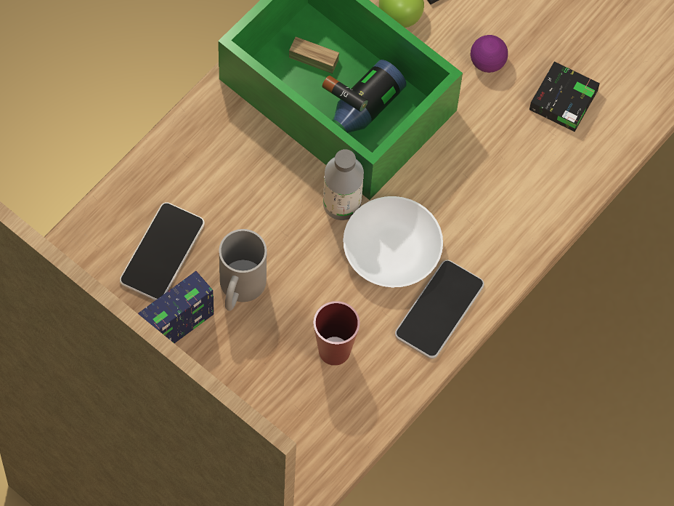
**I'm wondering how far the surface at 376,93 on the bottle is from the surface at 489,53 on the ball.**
About 0.18 metres

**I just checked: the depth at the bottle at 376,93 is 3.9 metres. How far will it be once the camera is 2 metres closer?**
1.9 metres

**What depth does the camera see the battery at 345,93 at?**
About 3.88 metres

